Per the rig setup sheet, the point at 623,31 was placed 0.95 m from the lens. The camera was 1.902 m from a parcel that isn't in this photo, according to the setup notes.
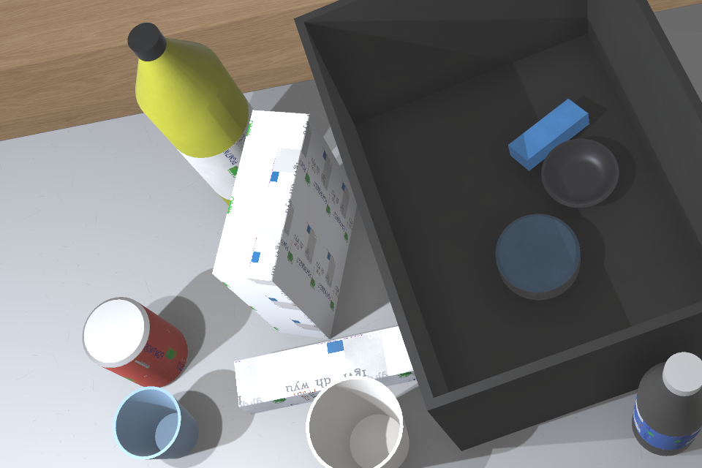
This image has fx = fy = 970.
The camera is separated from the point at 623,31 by 0.95 m.
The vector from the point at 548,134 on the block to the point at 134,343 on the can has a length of 0.491 m.
